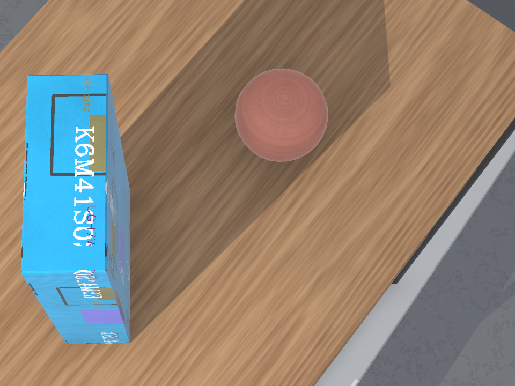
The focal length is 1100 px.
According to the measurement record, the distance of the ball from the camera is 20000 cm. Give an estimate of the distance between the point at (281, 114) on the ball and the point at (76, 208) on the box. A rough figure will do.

19 cm.

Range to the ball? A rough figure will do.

It looks closer to 65 cm, so I'd double-check that 20000 cm.

